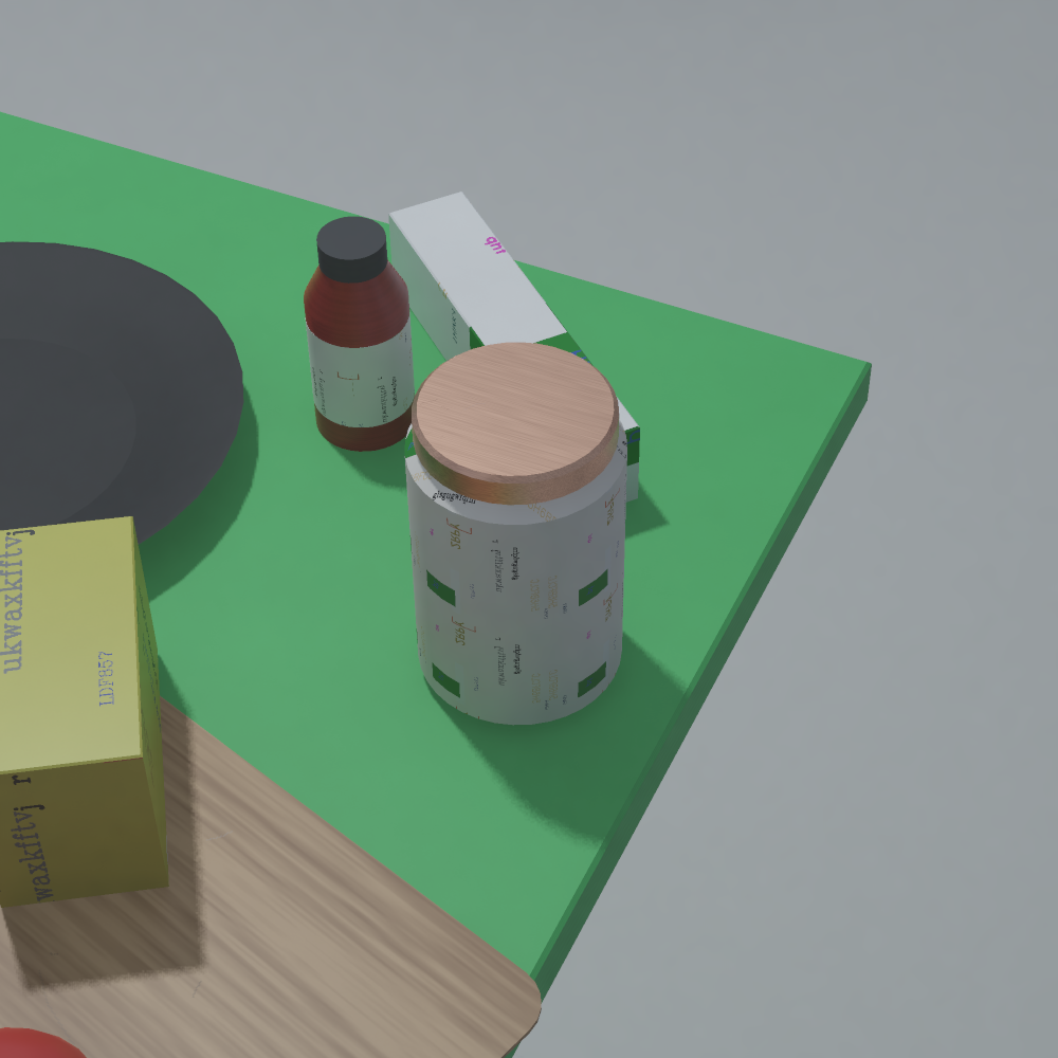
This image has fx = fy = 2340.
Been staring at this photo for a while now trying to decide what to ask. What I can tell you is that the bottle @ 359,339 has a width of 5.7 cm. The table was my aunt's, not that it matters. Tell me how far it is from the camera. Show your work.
True span = 5.7 cm (from the question)
Edge pixels: (306, 338), (410, 329)
Span in pixels = √((410 − 306)² + (338 − 329)²) = 104 px
Distance from the camera = focal length × true span ÷ span in pixels = 2340 × 5.7 ÷ 104 = 128.2 cm
